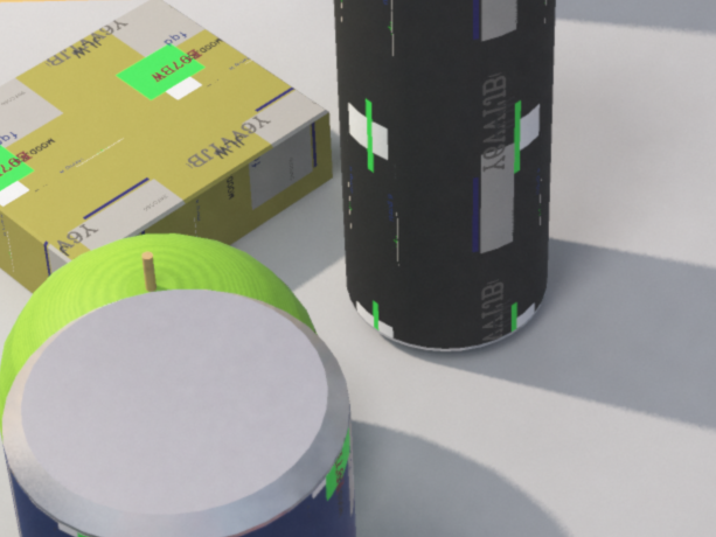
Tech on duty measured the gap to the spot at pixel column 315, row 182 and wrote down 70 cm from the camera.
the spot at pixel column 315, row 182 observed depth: 70 cm
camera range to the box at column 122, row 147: 67.8 cm
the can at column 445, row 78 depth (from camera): 58.8 cm
